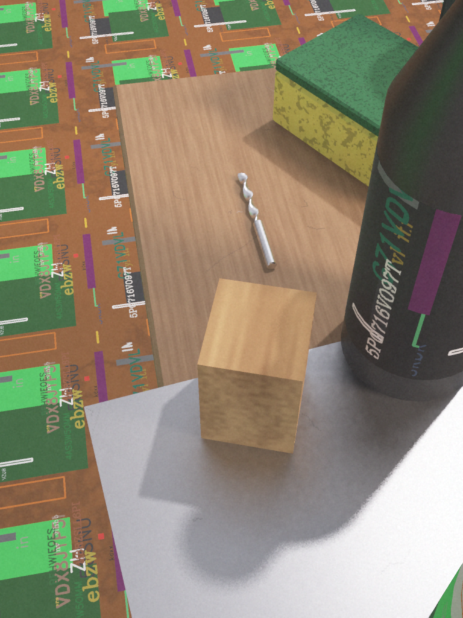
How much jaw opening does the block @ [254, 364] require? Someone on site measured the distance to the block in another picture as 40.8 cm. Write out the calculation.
Distance from the camera ~ 26.1 cm
Edges: (199, 356), (305, 373)
Apparent span = sqrt((305 - 199)**2 + (373 - 356)**2) = 107 px
Focal length ~ 810 px
Actual span = distance from the camera * apparent span / focal length = 26.1 * 107 / 810 = 3.4 cm
